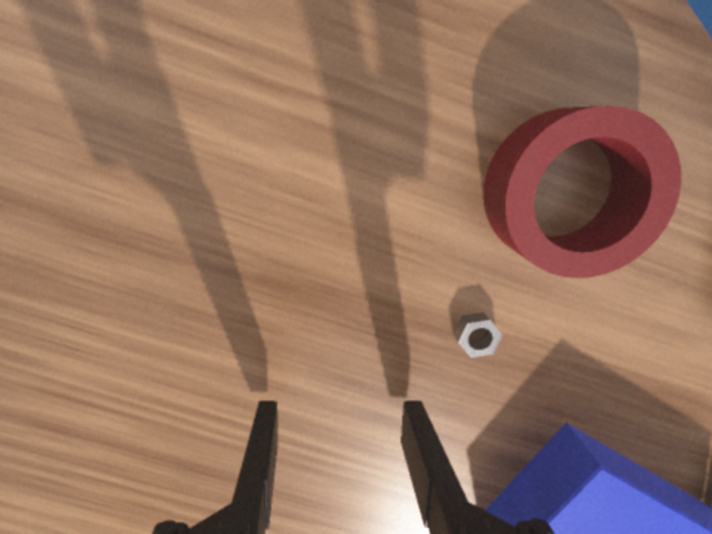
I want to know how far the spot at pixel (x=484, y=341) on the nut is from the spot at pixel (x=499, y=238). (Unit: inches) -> 1.4 in
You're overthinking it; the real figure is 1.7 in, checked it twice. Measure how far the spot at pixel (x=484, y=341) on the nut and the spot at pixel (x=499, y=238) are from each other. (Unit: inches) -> 1.7 in
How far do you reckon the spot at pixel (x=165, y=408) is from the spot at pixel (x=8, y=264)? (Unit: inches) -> 3.4 in
